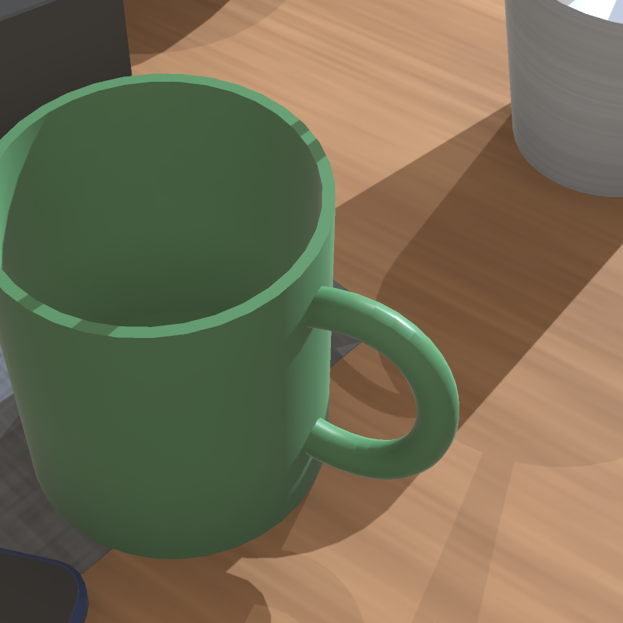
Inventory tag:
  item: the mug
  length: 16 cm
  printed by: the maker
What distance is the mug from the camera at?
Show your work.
Actual size = 16.0 cm, as given
Edges: (105, 81), (282, 520)
Size in the image = √((282 - 105)² + (520 - 81)²) = 473 px
Focal length ≈ 1370 px
Depth = focal length × actual size / size in the image = 1370 × 16.0 / 473 = 46.3 cm
